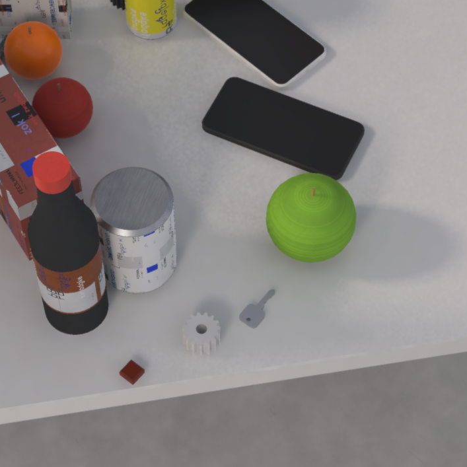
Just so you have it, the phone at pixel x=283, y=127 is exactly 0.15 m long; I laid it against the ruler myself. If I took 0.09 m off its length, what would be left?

0.06 m.

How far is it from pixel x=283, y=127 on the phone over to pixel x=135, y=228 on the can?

0.25 m.

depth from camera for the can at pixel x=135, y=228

1.23 m.

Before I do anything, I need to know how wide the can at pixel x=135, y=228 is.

0.07 m.

